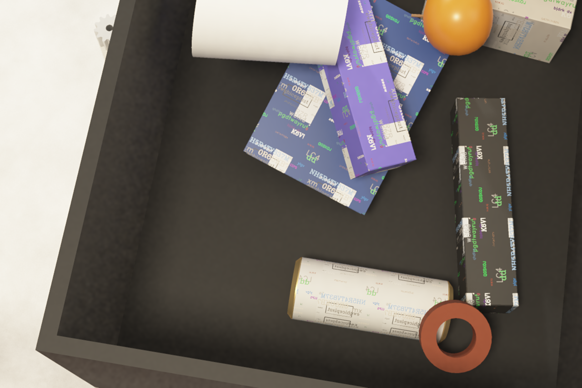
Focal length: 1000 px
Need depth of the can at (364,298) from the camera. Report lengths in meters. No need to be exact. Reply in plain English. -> The can at (364,298) sits about 0.82 meters away.
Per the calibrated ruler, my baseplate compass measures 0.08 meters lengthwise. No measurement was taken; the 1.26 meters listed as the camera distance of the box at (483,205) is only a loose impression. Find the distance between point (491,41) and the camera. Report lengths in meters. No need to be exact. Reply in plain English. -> About 0.93 meters from the camera.
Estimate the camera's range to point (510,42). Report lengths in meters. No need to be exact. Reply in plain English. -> Estimated at 0.92 meters.
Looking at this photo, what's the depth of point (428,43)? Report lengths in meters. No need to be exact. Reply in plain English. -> Close to 0.86 meters.
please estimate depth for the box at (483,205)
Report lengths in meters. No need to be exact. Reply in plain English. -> 0.86 meters or so.
